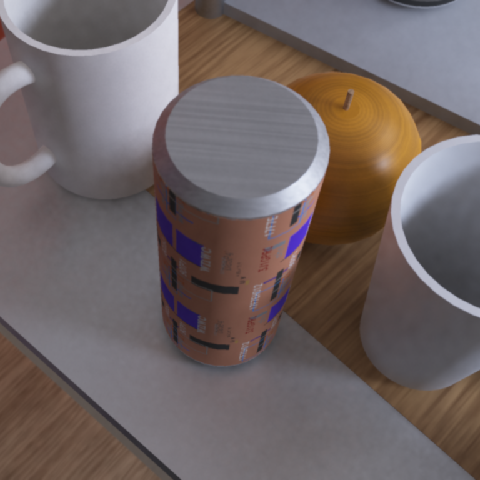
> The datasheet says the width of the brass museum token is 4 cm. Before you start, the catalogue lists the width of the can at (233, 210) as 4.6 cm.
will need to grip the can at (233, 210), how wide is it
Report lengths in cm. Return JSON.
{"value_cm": 4.6}
